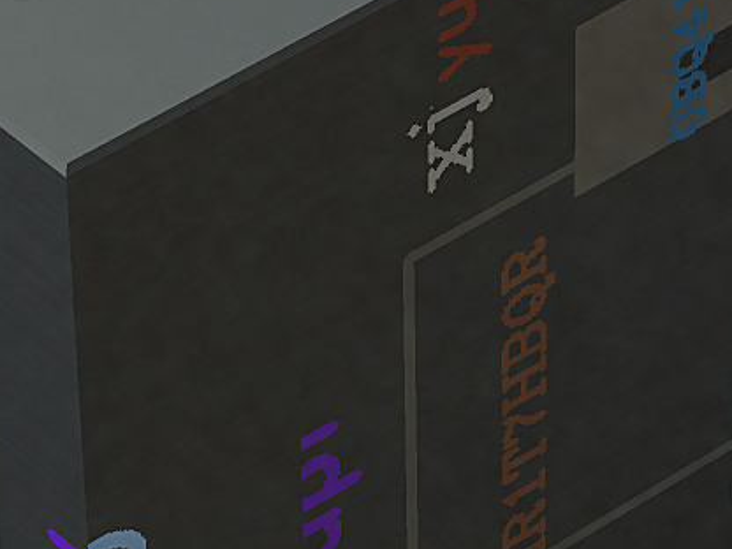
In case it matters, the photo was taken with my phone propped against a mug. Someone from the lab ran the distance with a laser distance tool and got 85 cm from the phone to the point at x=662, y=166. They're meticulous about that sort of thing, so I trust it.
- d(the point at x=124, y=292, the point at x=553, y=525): 10.8 cm
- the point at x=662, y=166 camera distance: 85 cm
